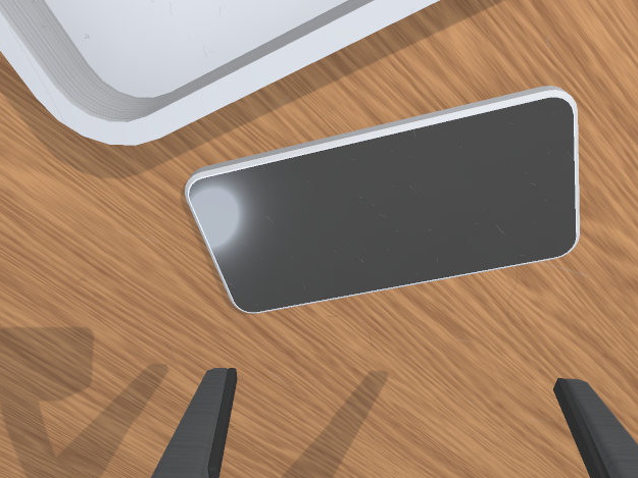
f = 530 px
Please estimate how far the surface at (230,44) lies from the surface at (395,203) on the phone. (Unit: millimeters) 81
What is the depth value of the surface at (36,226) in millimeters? 222
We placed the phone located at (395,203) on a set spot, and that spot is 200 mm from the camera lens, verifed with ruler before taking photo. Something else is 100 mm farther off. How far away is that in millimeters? 300
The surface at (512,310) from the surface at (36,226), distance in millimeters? 207
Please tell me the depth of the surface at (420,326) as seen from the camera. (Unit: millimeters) 242
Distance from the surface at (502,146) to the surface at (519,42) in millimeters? 34
